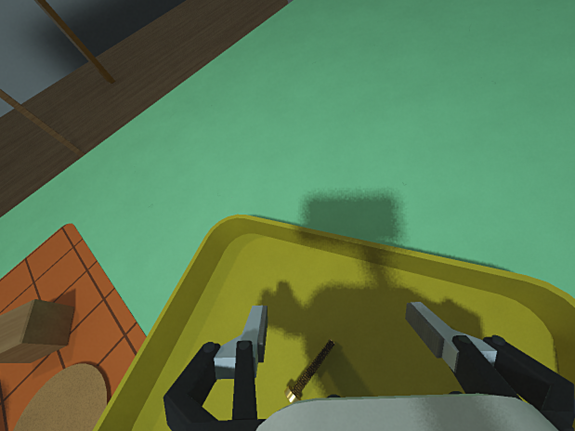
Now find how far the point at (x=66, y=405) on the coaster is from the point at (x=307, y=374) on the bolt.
202 millimetres
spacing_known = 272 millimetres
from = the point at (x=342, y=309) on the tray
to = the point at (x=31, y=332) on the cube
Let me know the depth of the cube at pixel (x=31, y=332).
207 millimetres
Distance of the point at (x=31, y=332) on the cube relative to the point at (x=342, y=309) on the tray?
272 millimetres
